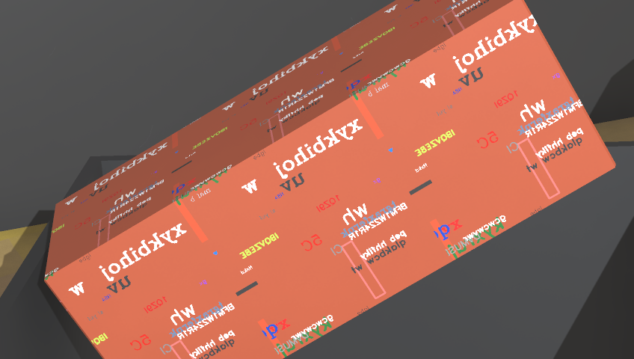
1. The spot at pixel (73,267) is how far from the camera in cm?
55.8
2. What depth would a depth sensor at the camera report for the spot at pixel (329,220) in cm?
56
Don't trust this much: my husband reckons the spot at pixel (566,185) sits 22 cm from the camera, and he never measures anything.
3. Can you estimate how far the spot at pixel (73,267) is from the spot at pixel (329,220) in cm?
9.1
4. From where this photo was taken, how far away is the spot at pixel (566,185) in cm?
56.4
